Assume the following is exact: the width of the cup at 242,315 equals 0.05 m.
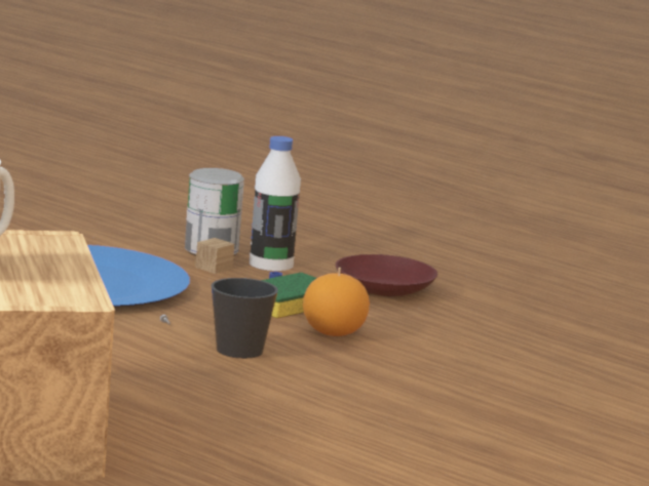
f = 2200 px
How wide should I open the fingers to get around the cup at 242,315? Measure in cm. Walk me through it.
Physical size = 5.0 cm (from the question)
No estimate is needed, so the answer is 5.0 cm.
